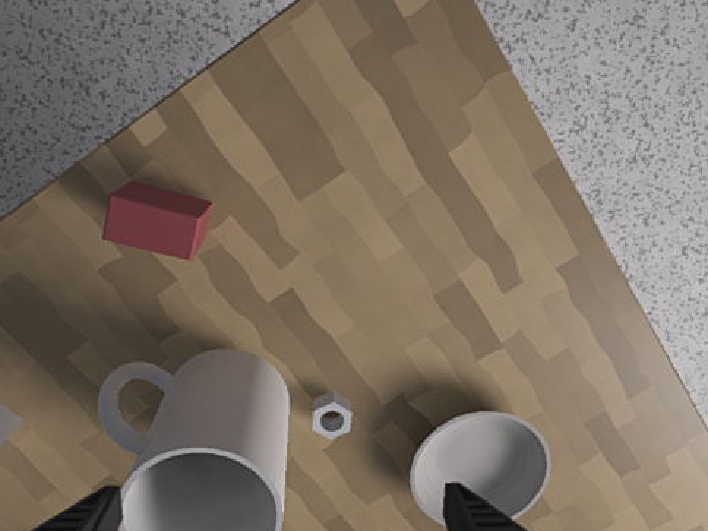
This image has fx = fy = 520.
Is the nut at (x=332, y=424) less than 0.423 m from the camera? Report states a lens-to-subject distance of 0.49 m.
Nope.
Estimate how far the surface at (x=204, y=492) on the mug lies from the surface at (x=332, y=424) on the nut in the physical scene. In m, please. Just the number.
0.124
